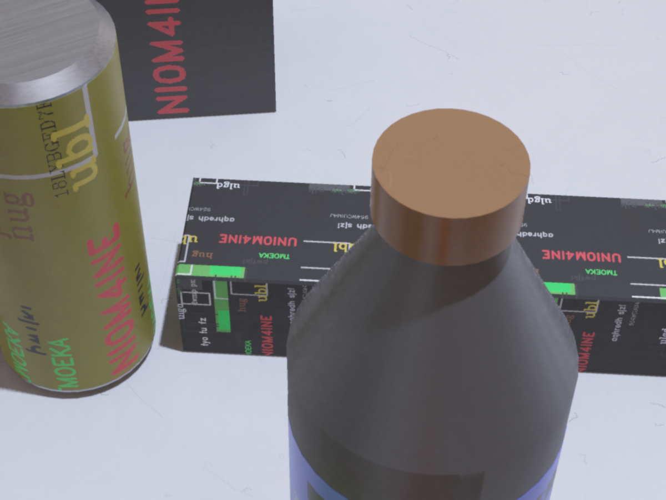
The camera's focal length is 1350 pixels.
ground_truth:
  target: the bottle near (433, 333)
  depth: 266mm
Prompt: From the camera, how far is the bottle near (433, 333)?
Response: 266mm

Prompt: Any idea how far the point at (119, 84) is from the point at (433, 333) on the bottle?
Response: 154mm

